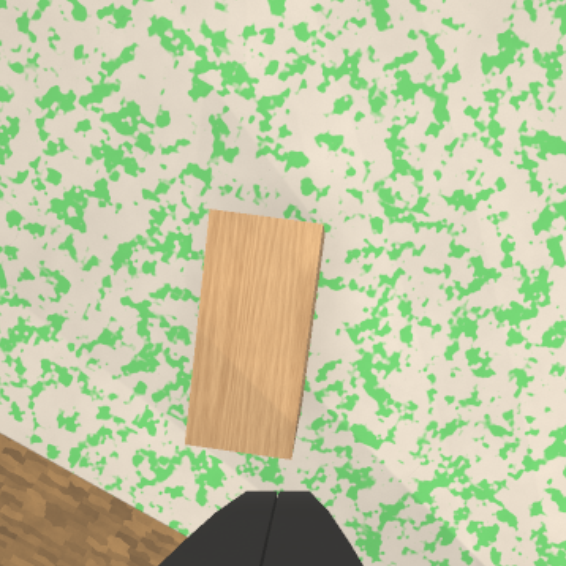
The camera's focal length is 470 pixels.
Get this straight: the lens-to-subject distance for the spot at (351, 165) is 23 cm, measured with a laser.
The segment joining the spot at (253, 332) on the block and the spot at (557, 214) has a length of 16.1 cm.
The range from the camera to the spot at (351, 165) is 23 cm.
